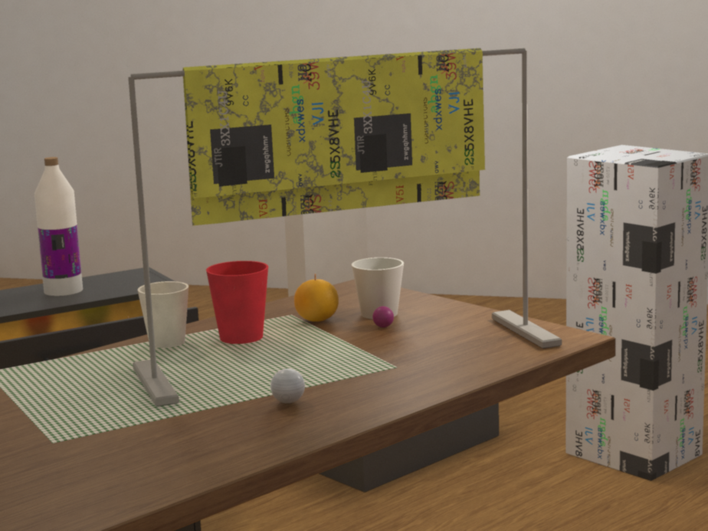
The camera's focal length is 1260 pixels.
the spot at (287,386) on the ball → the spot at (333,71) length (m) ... 0.41
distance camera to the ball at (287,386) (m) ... 1.54
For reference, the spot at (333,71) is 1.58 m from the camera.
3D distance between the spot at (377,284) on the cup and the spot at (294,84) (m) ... 0.38
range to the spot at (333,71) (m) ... 1.58
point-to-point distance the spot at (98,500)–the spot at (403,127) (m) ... 0.63
